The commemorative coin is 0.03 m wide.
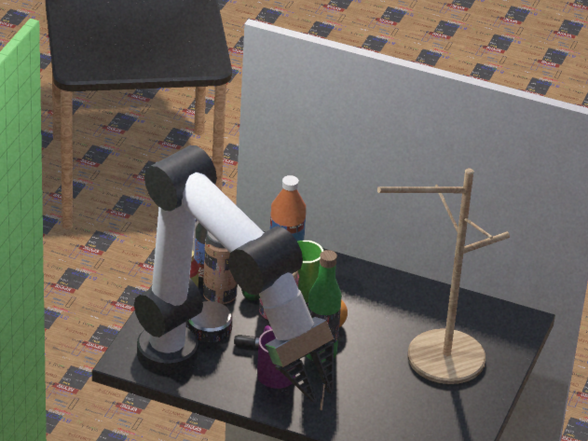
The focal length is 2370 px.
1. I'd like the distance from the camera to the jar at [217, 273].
4.44 m
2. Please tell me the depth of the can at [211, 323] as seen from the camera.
4.4 m
